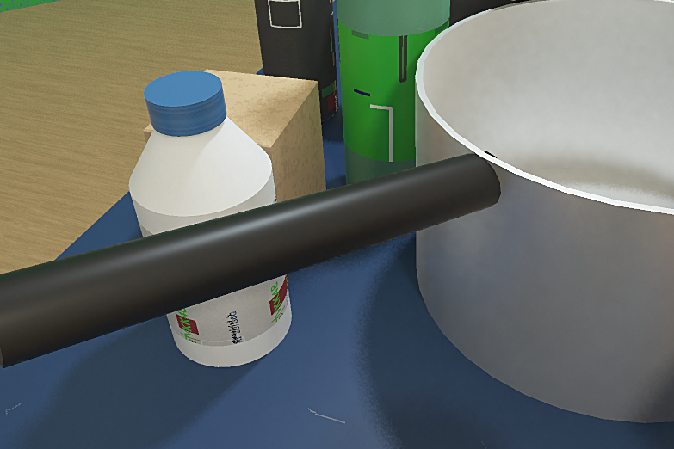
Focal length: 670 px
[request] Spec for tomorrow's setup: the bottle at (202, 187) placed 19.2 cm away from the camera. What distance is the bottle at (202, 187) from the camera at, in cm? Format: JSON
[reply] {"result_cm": 26.4}
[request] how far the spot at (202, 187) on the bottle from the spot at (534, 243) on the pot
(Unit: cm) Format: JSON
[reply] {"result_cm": 12.9}
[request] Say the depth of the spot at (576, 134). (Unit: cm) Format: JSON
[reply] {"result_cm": 41.5}
